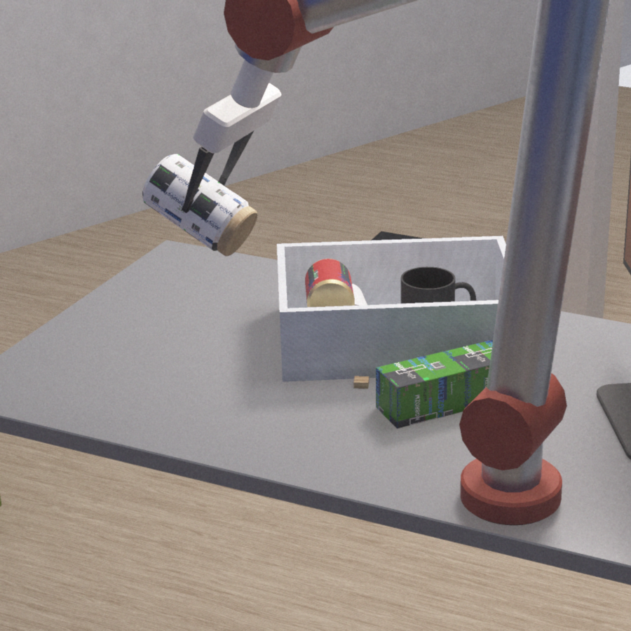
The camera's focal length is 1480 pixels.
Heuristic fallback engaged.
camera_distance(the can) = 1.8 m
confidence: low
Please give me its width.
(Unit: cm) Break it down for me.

Depth ≈ 229.1 cm
Opposite edges: (305, 283), (351, 281)
Size in the image = √((351 - 305)² + (283 - 281)²) = 46 px
Real size = depth × size in the image / focal length = 229.1 × 46 / 1480 = 7.1 cm
